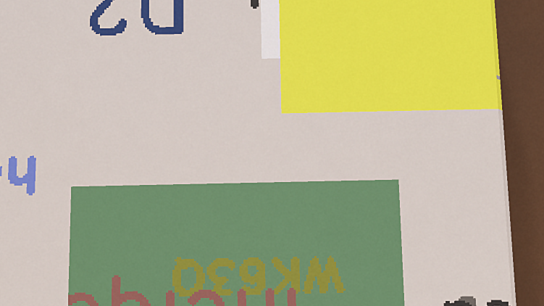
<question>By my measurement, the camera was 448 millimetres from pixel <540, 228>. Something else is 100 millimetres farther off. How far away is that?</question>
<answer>548 millimetres</answer>
